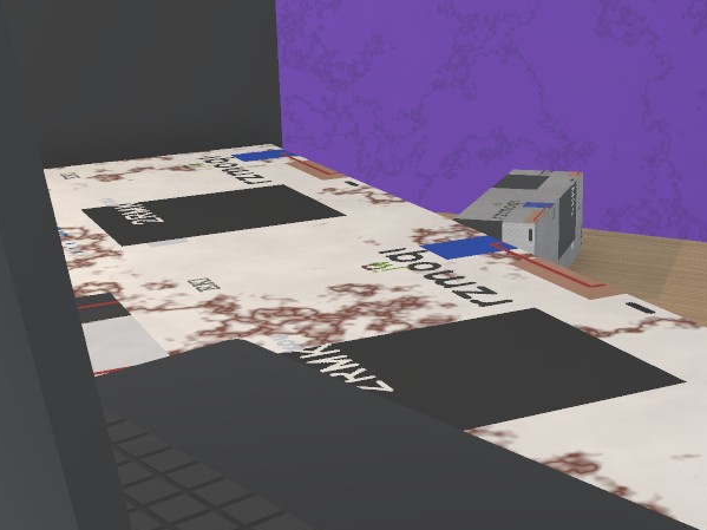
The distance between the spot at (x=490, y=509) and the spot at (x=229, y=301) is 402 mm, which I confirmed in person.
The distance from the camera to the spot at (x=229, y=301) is 911 mm.
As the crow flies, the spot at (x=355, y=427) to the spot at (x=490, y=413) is 91 mm.
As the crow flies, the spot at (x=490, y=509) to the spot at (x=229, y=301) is 402 mm.
